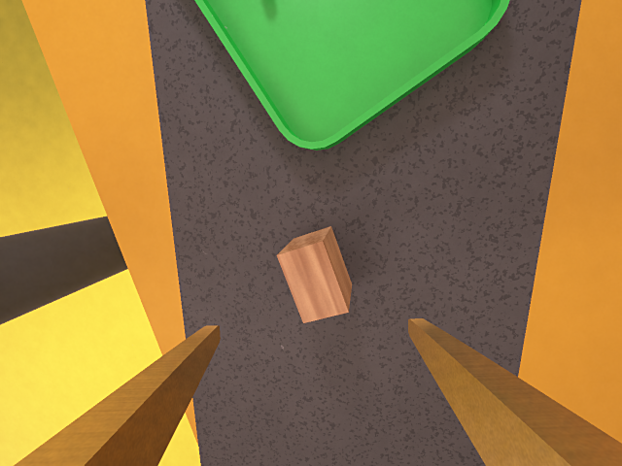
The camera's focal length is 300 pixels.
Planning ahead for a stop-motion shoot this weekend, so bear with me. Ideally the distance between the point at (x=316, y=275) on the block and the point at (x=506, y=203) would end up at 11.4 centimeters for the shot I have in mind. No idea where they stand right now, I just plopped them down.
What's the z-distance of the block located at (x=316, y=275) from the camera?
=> 17.1 centimeters
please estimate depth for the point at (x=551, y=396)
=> 20.5 centimeters
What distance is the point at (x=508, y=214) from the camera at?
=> 18.3 centimeters
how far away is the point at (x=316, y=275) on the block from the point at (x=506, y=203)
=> 12.6 centimeters
